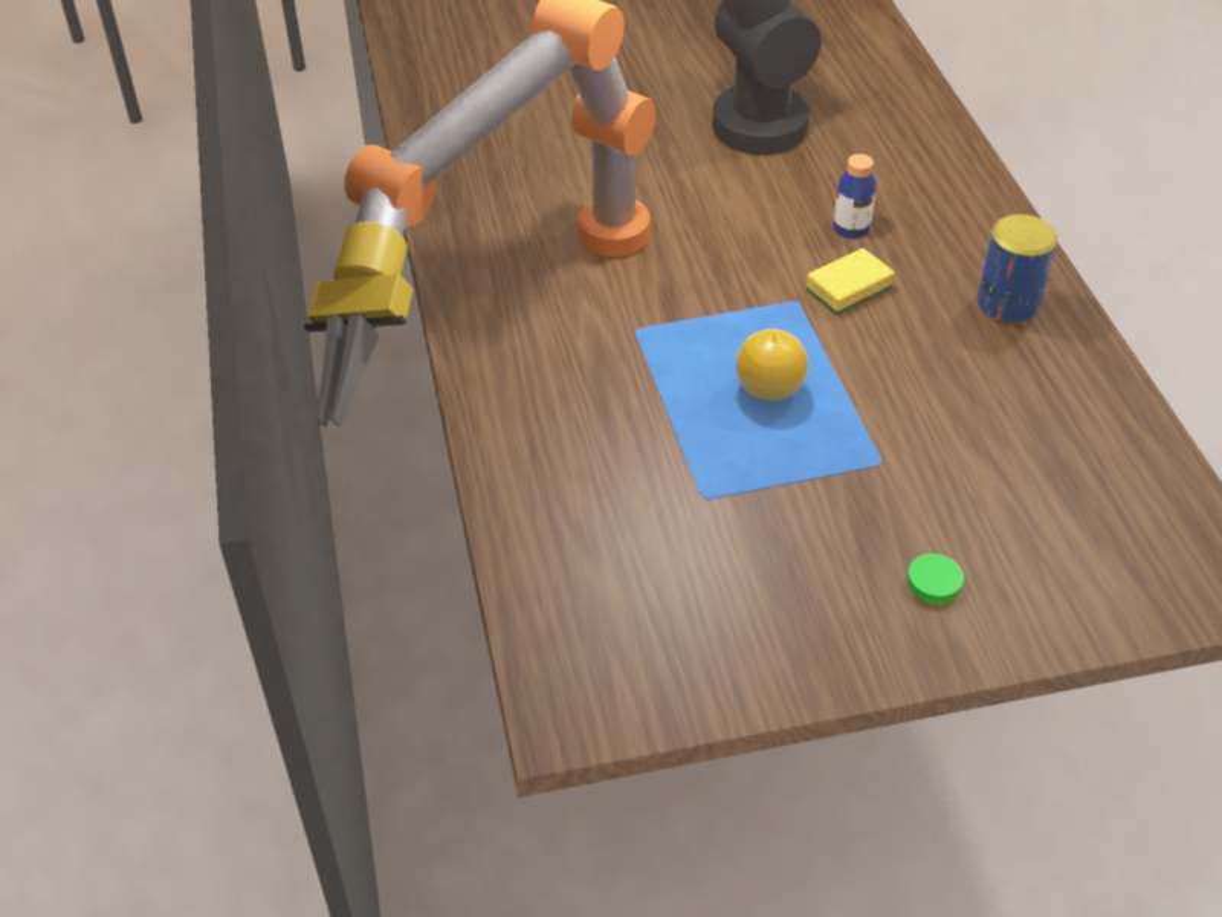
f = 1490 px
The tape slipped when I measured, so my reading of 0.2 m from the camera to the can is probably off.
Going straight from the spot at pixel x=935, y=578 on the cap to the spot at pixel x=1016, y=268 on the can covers 0.4 m.
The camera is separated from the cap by 1.5 m.
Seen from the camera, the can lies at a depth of 1.7 m.
